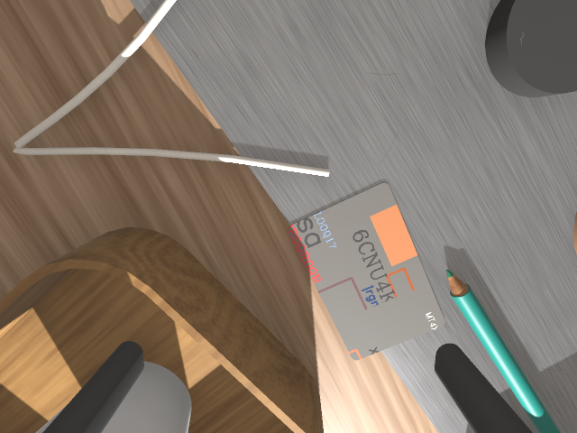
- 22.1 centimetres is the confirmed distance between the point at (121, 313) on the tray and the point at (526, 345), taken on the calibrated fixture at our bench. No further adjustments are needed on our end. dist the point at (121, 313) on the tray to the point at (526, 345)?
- 22.1 centimetres
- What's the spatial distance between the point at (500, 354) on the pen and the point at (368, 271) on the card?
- About 8.1 centimetres
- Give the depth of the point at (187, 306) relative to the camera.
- About 13.6 centimetres
